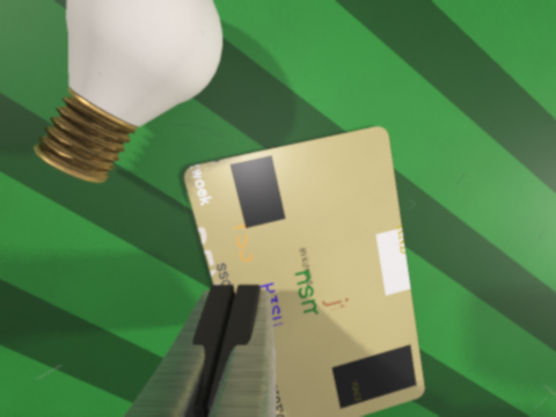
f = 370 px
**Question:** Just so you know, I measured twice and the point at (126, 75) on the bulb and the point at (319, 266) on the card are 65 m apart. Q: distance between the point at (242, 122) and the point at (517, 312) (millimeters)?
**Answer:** 103 millimetres

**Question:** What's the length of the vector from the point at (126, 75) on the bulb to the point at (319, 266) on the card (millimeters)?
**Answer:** That 65 m doesn't fit this picture. I'd estimate 65 millimetres.

